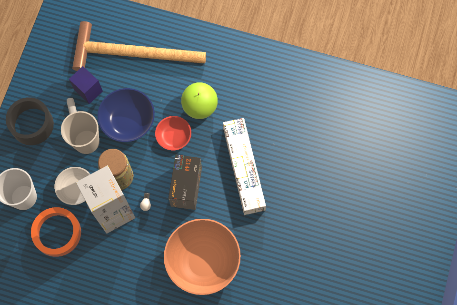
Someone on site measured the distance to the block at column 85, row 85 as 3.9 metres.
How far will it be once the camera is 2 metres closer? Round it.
1.9 metres
